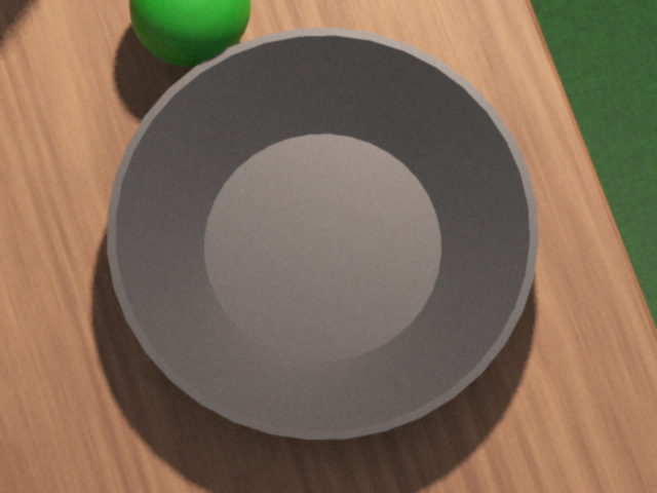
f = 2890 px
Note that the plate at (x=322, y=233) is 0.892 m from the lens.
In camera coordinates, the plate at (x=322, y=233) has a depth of 0.892 m.
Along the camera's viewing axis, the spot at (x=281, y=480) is 0.873 m out.
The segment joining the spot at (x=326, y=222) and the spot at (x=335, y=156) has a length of 0.022 m.
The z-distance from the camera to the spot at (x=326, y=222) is 0.893 m.
